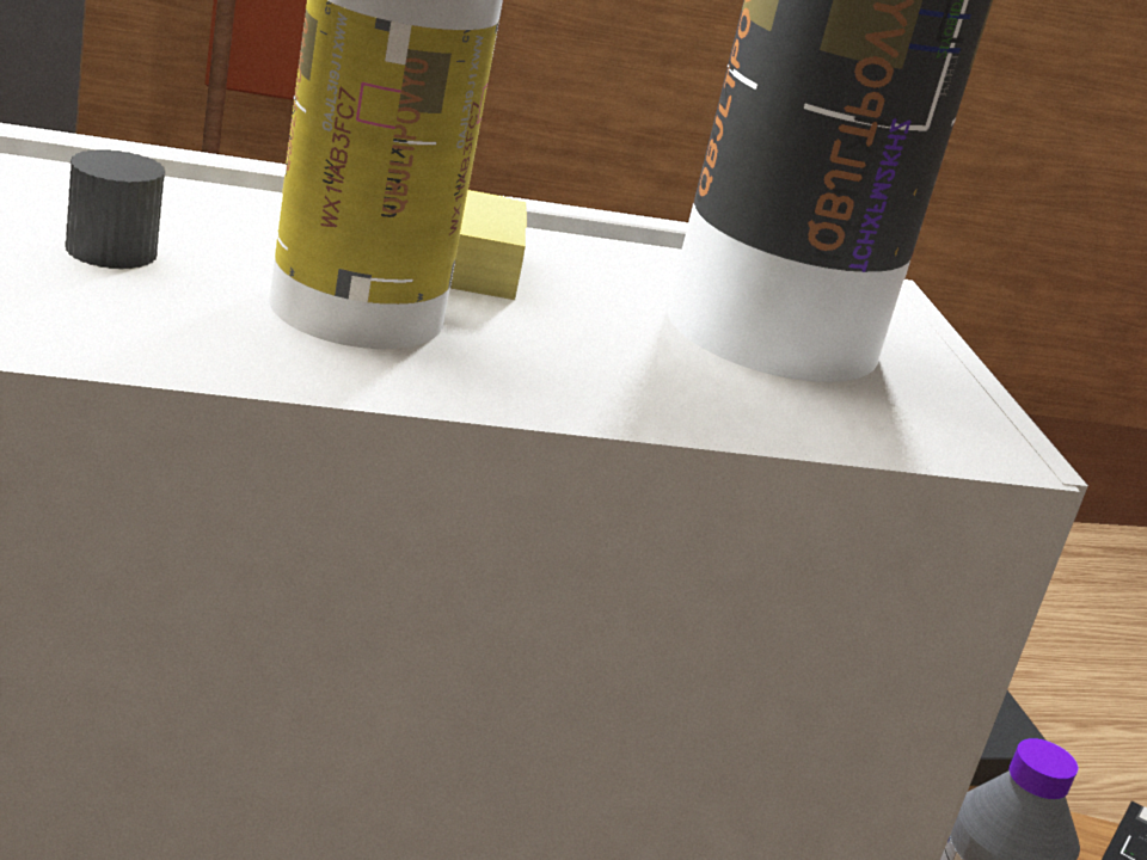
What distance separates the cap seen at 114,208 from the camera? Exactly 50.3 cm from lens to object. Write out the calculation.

Depth = 50.3 cm, as given
Answer: 50.3 cm
